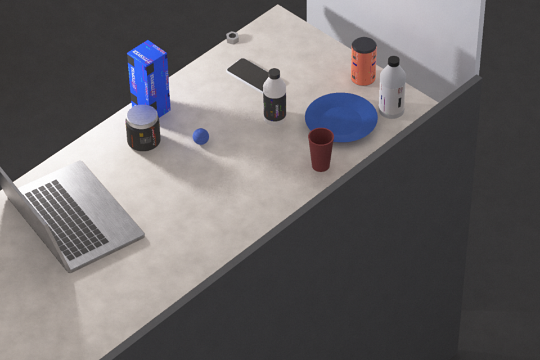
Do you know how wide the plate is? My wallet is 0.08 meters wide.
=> 0.19 meters
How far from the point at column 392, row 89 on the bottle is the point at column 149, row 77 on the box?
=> 0.63 meters
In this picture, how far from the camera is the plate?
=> 4.91 meters
